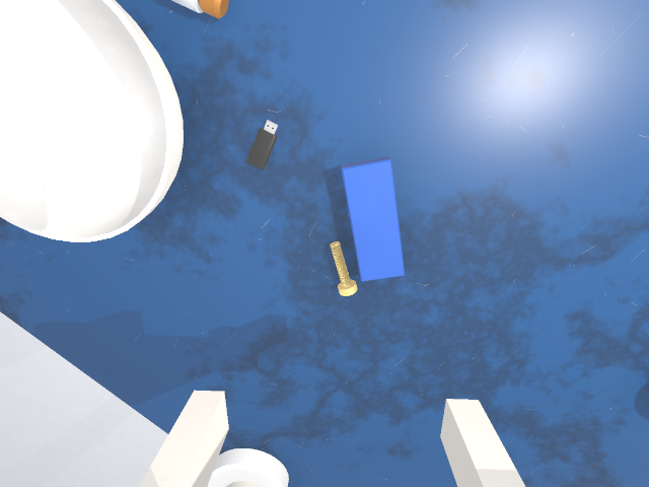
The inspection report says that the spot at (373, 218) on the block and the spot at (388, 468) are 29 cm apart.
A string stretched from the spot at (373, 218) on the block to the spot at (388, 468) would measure 29 cm.
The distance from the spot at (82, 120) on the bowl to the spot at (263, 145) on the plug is 12.9 cm.
